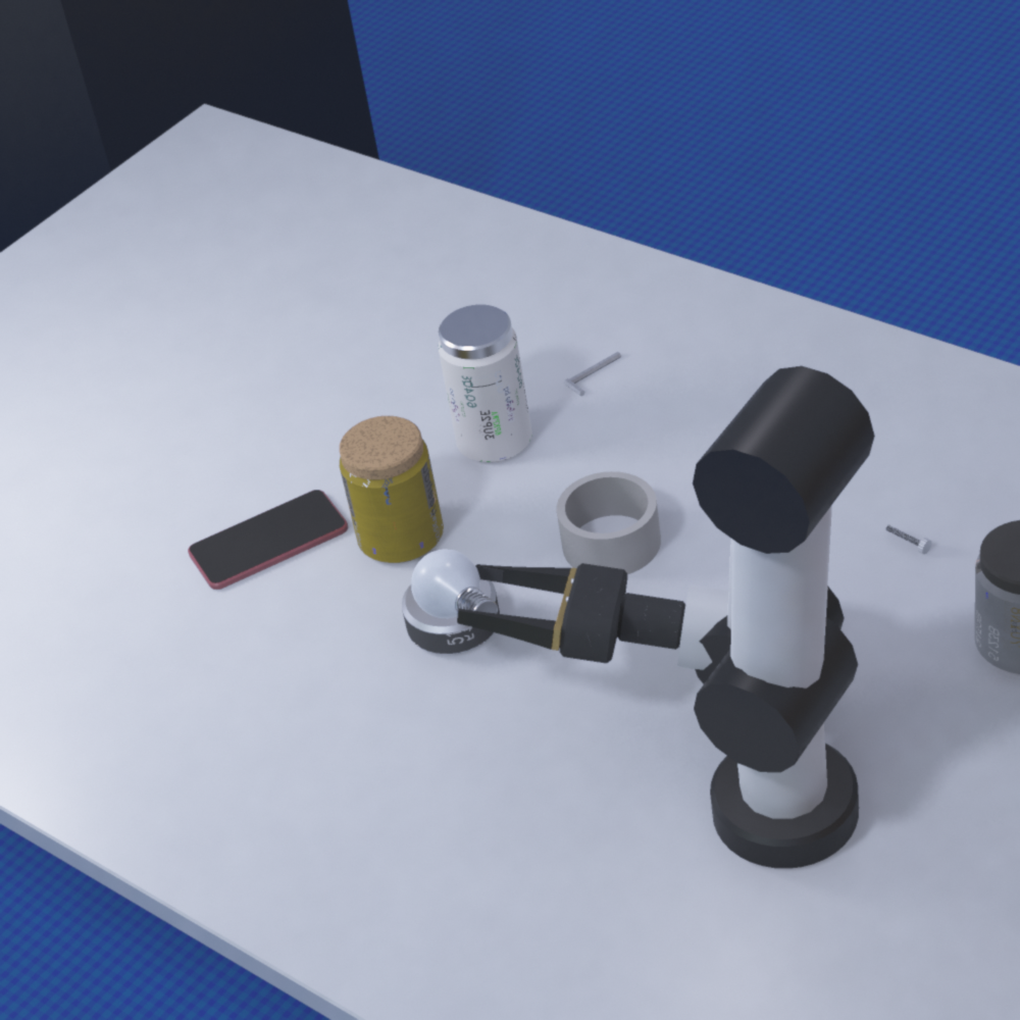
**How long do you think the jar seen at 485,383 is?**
The longest visible dimension of the jar seen at 485,383 is 15 cm.

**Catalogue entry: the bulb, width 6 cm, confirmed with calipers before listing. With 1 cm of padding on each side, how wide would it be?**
It works out to 8 cm.

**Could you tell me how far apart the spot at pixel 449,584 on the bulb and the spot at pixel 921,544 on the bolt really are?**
Measured point to point, the spot at pixel 449,584 on the bulb and the spot at pixel 921,544 on the bolt are 46 cm apart.

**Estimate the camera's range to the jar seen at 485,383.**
In camera coordinates, the jar seen at 485,383 has a depth of 218 cm.

